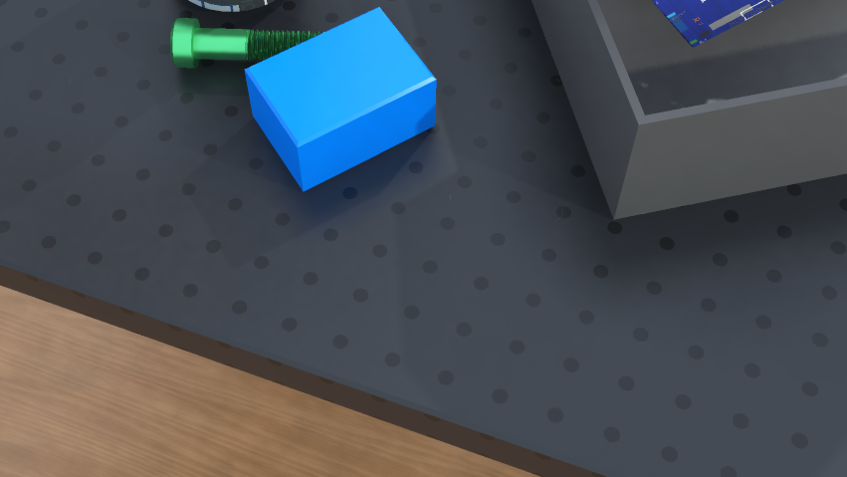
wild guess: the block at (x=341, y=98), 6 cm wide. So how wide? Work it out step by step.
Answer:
Depth ~ 57.8 cm
Opposite edges: (265, 134), (419, 57)
Span in pixels = sqrt((419 - 265)**2 + (134 - 57)**2) = 172 px
Focal length ~ 1230 px
True span = depth * span in pixels / focal length = 57.8 * 172 / 1230 = 8.1 cm
